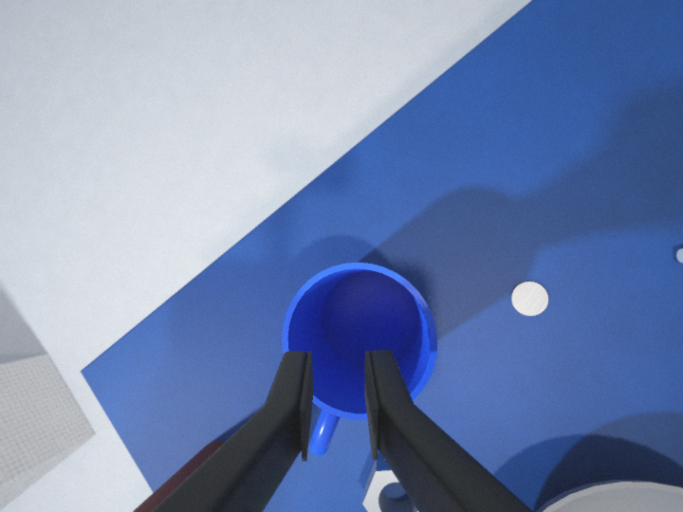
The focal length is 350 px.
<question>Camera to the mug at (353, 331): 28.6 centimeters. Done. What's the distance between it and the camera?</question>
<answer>28.6 centimeters</answer>
